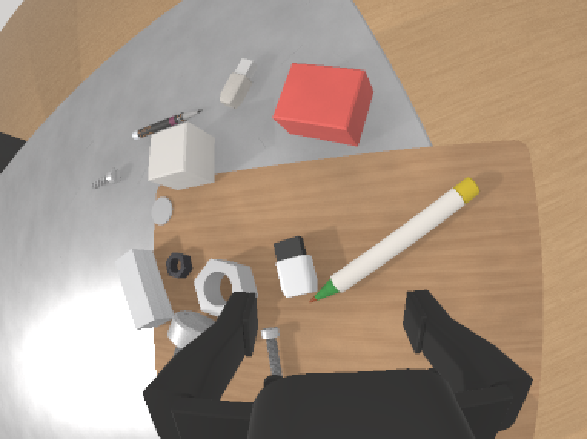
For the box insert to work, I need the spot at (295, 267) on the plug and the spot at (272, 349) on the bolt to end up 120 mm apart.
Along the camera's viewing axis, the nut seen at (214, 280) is 255 mm out.
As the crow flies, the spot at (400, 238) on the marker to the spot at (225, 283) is 135 mm.
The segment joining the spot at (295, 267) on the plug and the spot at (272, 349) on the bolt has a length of 60 mm.
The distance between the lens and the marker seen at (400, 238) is 203 mm.
